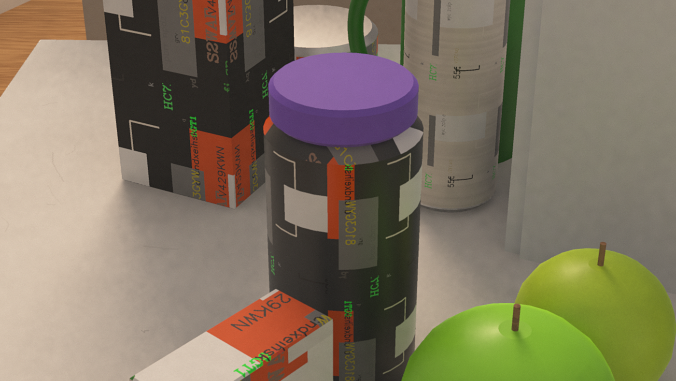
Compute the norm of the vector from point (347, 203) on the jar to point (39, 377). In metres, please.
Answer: 0.169 m
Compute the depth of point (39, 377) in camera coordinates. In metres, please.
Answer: 0.5 m
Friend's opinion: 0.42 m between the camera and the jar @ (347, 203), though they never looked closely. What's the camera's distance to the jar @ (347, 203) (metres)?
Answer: 0.429 m
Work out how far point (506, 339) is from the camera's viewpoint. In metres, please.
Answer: 0.401 m
